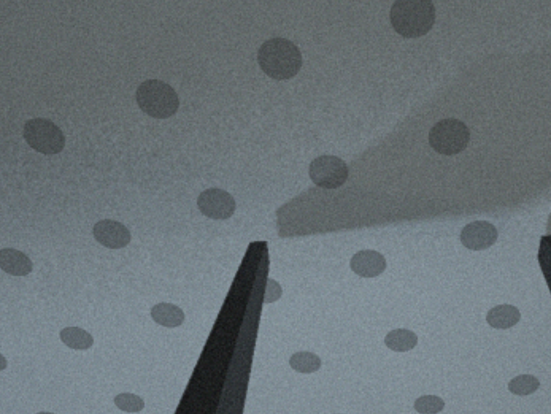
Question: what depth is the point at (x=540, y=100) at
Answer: The camera is 10.5 centimetres from the point at (x=540, y=100).

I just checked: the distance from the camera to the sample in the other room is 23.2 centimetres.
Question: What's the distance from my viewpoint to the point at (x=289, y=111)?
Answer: 11.7 centimetres or so.

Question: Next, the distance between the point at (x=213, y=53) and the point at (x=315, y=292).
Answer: 6.9 centimetres or so.

